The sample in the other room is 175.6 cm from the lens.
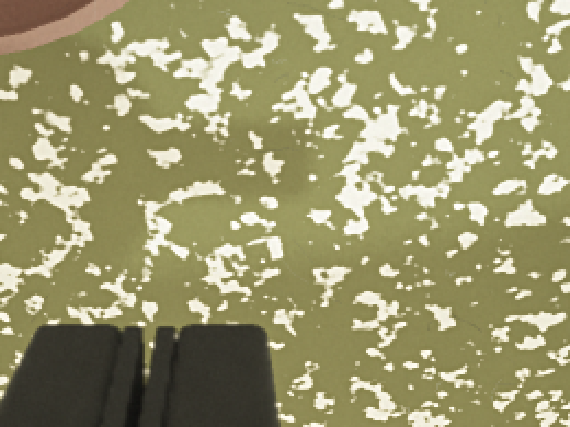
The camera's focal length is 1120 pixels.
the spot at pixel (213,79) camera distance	21.7 cm
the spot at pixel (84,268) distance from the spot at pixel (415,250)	7.3 cm
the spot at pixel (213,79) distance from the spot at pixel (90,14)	5.3 cm
